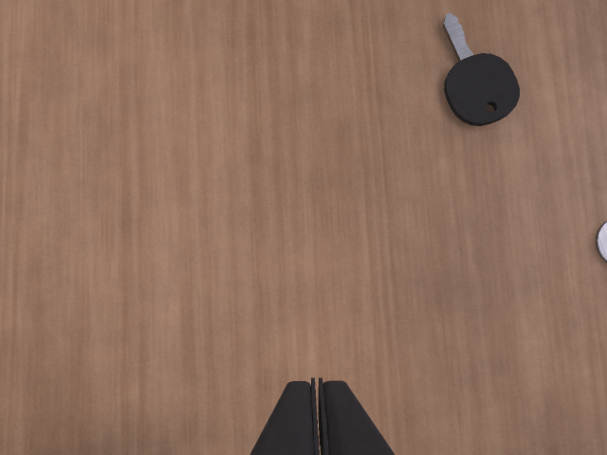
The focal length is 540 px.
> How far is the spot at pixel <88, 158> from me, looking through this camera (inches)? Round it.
8
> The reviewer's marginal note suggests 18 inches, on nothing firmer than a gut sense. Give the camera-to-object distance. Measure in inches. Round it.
8
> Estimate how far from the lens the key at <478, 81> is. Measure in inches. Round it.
8
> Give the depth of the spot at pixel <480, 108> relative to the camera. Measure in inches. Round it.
8
